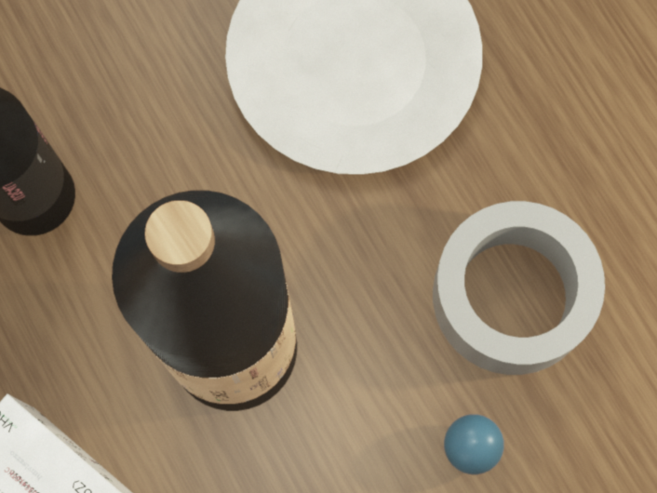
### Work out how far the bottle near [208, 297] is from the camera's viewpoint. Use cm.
60.4 cm.

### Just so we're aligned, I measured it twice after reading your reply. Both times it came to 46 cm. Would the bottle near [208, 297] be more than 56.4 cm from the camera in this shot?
No.

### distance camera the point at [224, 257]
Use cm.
45.6 cm.

